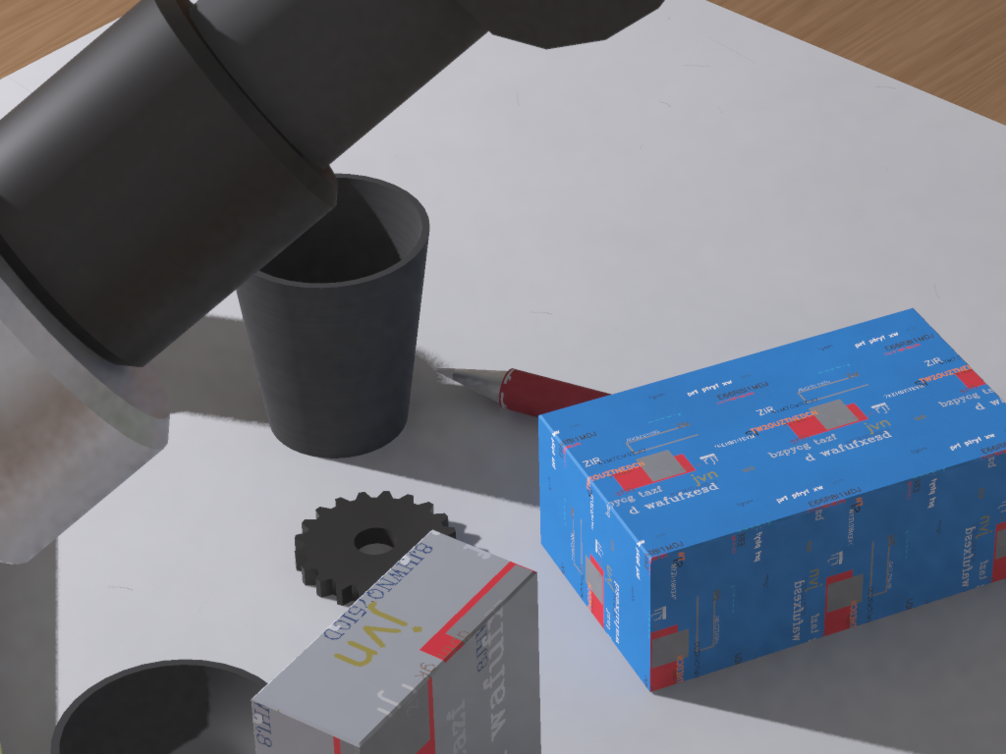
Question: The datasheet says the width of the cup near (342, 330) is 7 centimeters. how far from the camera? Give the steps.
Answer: Actual span = 7.0 cm (given)
Edges: (240, 304), (418, 325)
Apparent span = sqrt((418 - 240)^2 + (325 - 304)^2) = 179 px
Focal length ≈ 3360 px
Depth = focal length * actual span / apparent span = 3360 * 7.0 / 179 = 131.4 cm
